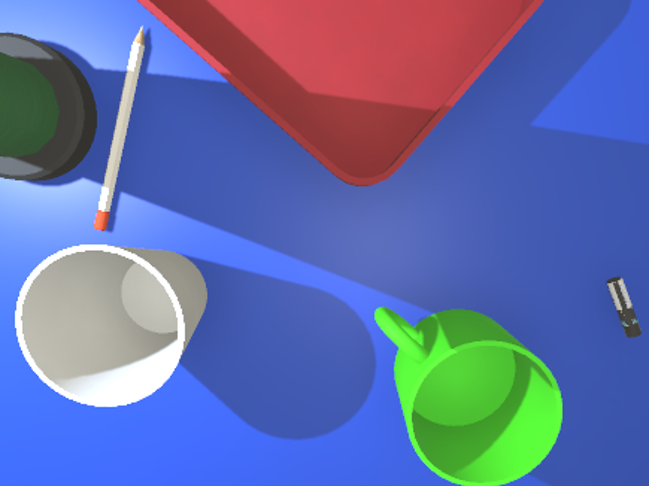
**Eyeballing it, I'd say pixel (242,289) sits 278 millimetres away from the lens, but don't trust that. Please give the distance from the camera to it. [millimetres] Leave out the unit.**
365

